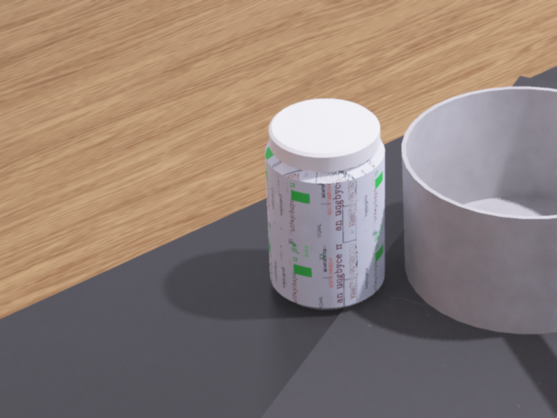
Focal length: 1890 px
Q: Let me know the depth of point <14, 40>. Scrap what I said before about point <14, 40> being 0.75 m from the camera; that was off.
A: 3.3 m.
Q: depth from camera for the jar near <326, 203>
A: 1.24 m.
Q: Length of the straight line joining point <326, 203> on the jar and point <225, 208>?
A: 1.59 m.
